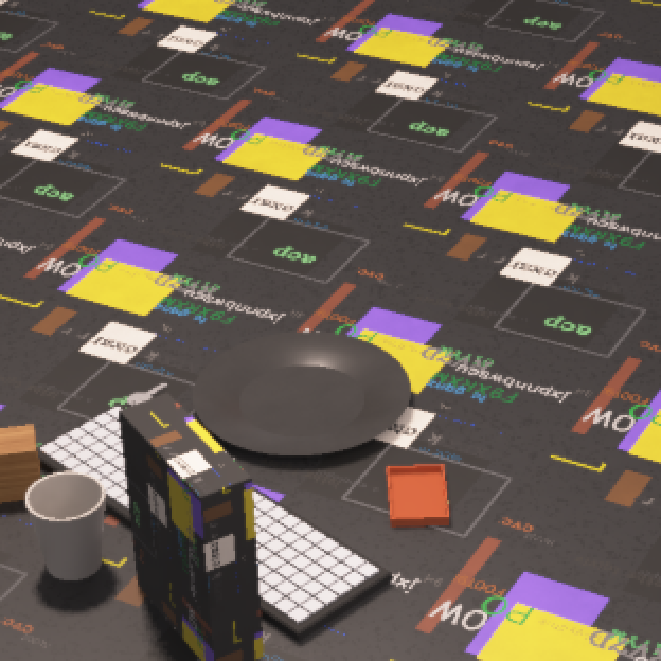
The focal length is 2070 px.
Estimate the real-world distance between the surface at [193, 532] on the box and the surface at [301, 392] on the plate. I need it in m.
0.49 m

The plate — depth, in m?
2.35 m

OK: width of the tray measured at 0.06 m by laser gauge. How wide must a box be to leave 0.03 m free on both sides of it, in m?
0.12 m

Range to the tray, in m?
2.17 m

